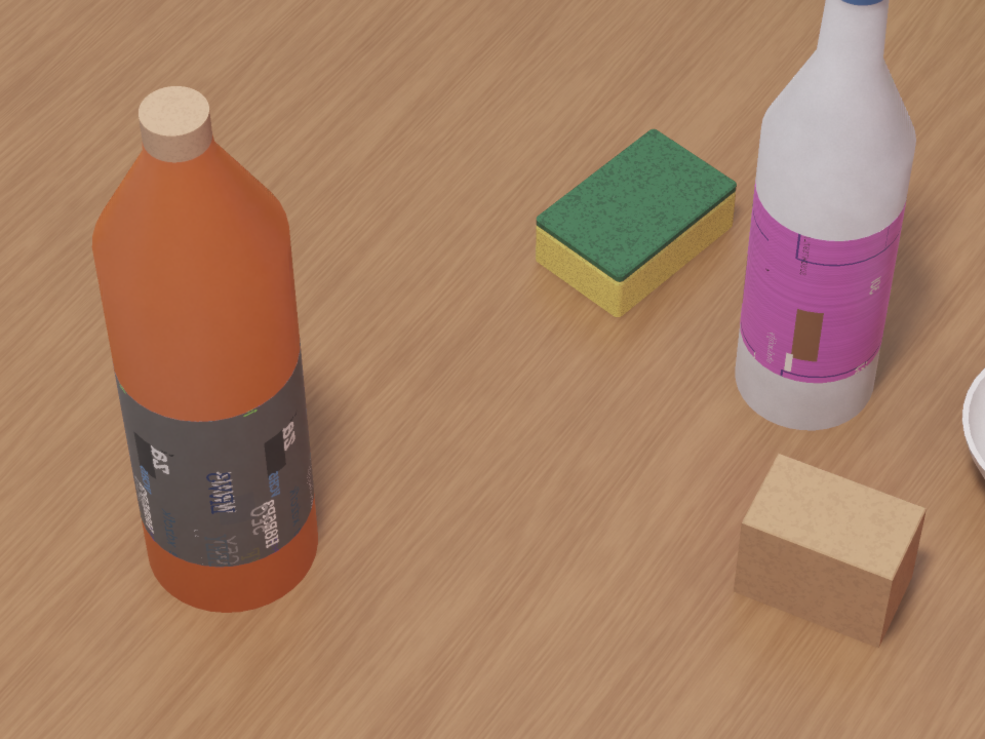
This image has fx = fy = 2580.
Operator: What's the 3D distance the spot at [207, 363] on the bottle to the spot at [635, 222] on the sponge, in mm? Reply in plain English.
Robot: About 351 mm.
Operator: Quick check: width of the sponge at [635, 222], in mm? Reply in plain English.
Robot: 73 mm or so.
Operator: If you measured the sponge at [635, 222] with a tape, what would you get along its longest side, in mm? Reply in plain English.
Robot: 106 mm or so.
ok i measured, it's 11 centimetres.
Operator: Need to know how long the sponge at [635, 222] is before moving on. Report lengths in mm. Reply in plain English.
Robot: 110 mm, as you mentioned.
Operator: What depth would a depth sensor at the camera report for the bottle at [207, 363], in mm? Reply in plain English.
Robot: It's 1195 mm away.
